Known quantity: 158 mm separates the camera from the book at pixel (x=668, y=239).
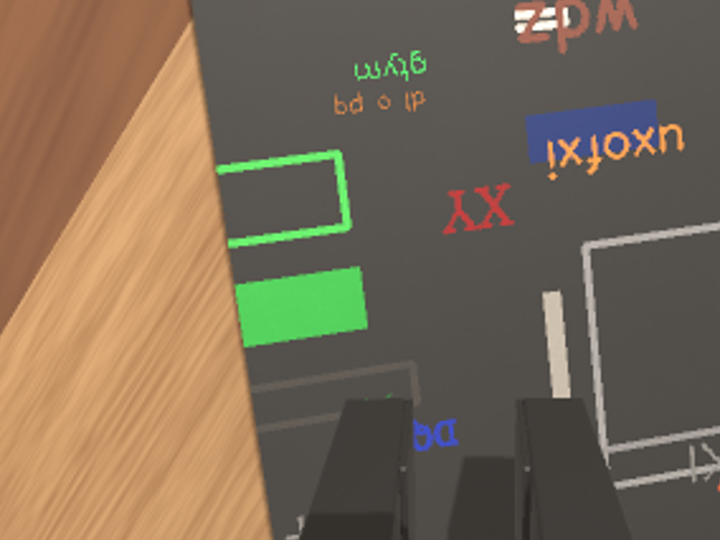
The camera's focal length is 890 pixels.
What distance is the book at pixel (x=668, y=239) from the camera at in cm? 15.8
